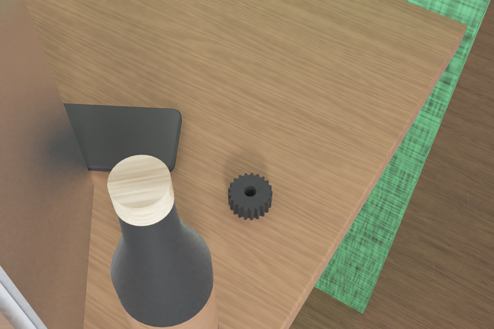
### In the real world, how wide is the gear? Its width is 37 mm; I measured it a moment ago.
37 mm

